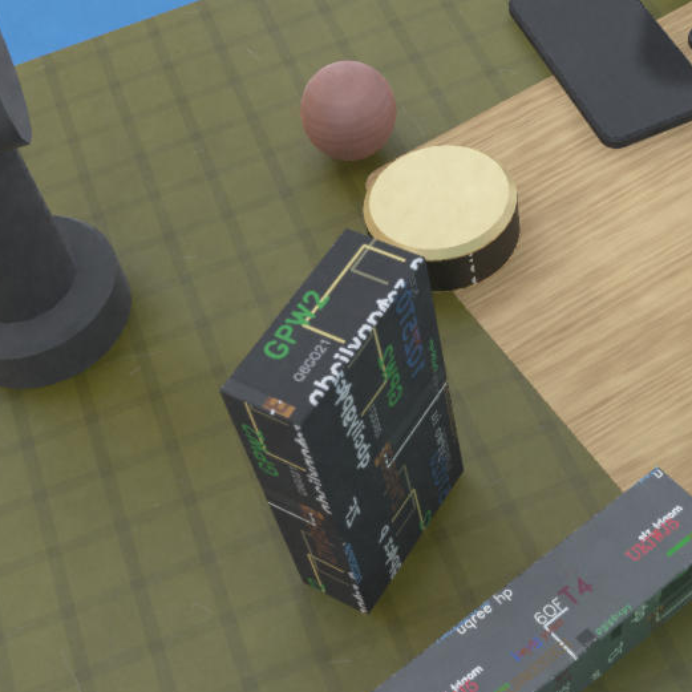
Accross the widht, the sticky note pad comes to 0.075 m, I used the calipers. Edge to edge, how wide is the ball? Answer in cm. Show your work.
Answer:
Depth ≈ 74.7 cm
Endpoints: (300, 110), (395, 110)
Apparent size = 395 - 300 = 95 px
Focal length ≈ 1300 px
Real size = depth × apparent size / focal length = 74.7 × 95 / 1300 = 5.5 cm
